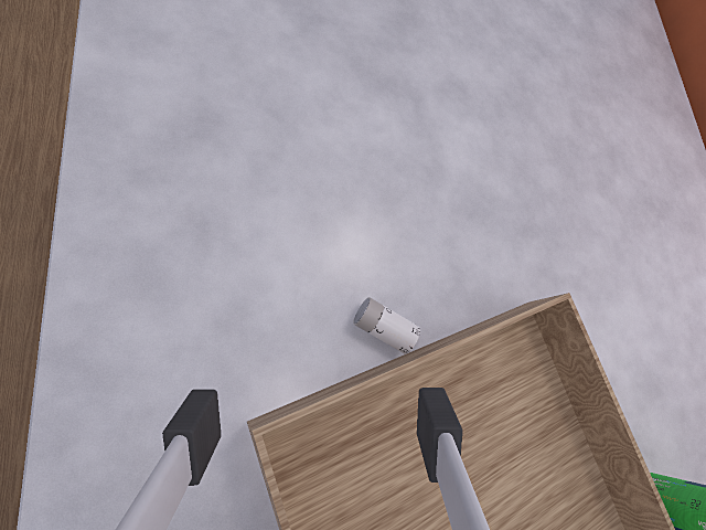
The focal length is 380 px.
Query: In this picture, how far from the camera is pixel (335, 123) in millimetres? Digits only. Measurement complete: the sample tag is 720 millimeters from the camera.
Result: 371
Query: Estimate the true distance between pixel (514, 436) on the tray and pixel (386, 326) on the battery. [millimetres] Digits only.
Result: 161
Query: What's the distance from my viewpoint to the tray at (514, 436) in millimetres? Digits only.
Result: 342
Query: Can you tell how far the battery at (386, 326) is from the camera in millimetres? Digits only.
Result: 306
